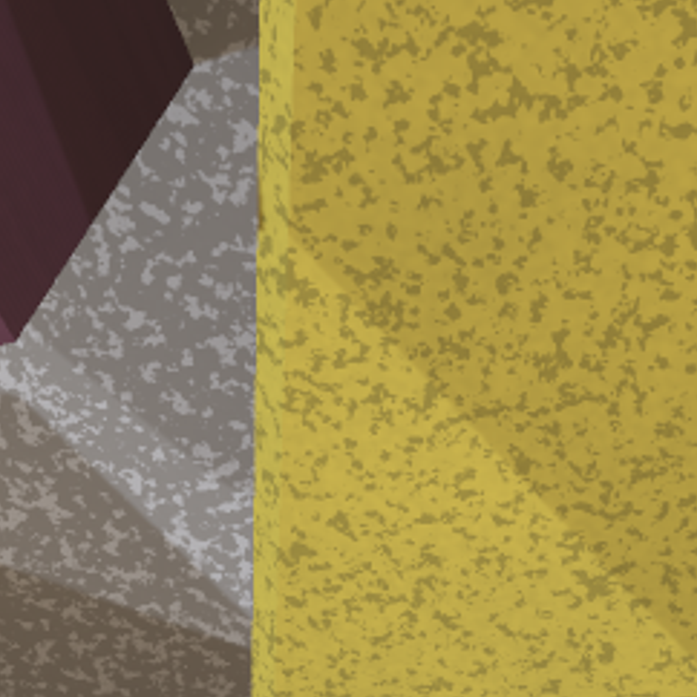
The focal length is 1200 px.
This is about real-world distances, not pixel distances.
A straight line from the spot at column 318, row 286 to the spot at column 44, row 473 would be 68 mm long.
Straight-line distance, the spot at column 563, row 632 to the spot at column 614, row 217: 31 mm.
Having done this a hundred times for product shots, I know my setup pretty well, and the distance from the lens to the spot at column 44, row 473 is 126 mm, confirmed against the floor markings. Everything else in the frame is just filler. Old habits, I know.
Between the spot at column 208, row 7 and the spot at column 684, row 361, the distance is 51 mm.
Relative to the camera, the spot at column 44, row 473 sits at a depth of 126 mm.
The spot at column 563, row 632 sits 78 mm from the camera.
